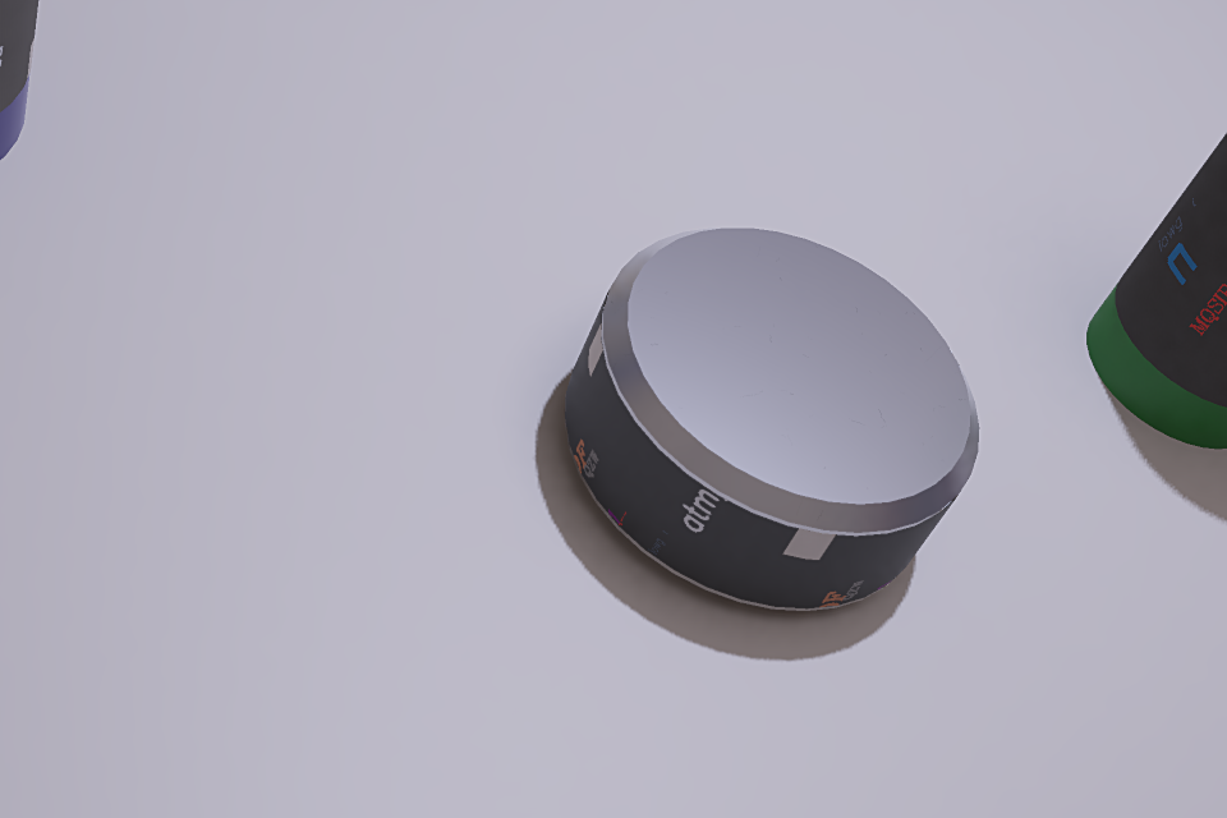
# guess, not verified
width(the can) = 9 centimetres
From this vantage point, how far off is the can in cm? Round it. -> Approx. 36 centimetres
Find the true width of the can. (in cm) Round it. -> Approx. 8 centimetres
